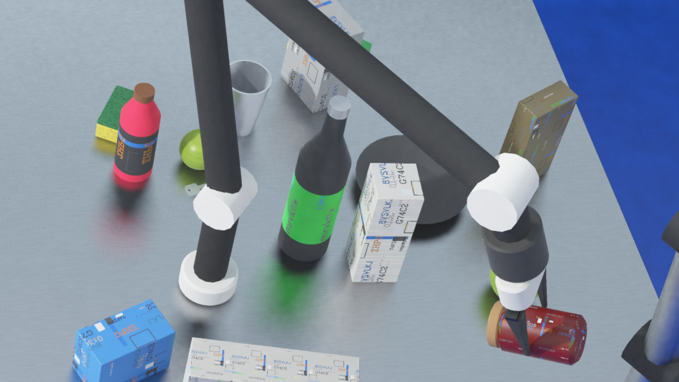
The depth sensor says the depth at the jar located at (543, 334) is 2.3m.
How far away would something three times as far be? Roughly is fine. 6.9m
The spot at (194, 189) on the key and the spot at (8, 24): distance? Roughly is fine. 0.4m
